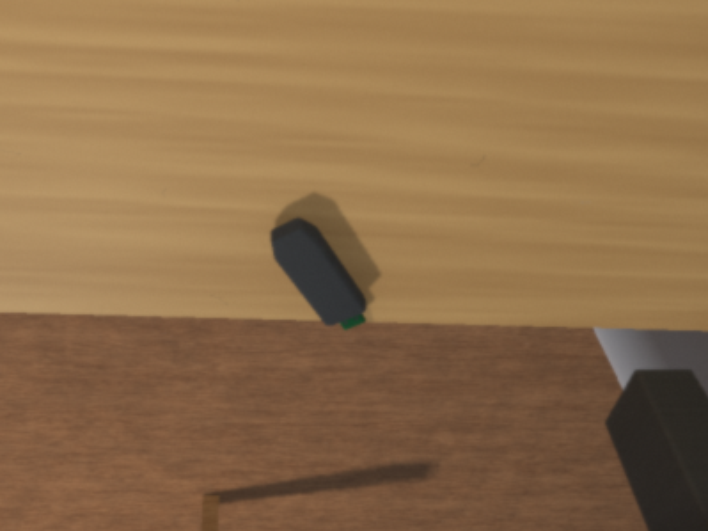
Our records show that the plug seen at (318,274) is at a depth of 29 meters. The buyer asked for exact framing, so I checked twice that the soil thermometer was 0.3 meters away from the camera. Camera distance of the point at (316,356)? 1.323 meters.
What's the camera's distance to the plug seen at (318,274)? I think there's been a mix-up: it looks like 0.213 meters, not 29 meters.
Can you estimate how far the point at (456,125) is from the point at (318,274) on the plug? 0.057 meters.
